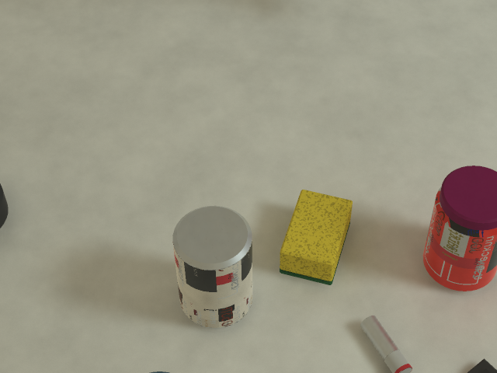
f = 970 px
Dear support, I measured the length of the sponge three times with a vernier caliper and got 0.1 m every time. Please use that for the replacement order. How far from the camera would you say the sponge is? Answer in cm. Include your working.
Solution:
Physical size: about 10.0 cm (given)
Opposite edges: (302, 278), (327, 195)
Size in the image = sqrt((327 - 302)^2 + (278 - 195)^2) = 87 px
Depth = focal length * physical size / size in the image = 970 * 10.0 / 87 = 111.5 cm
